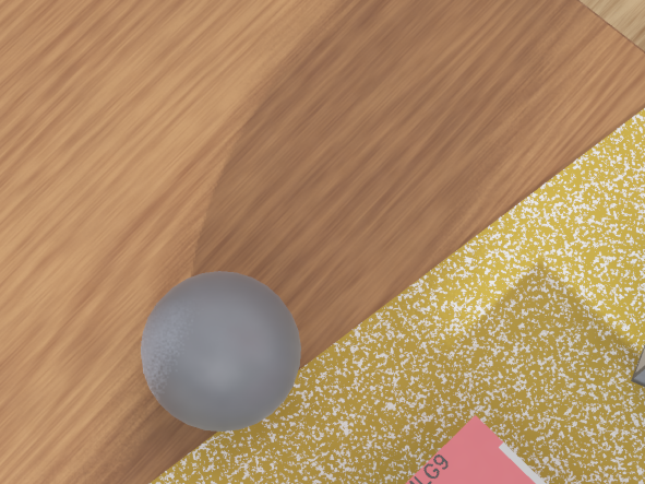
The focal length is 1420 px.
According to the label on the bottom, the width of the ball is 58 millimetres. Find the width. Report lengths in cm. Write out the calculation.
Real size ≈ 5.8 cm (your figure)
So the width is 5.8 cm.
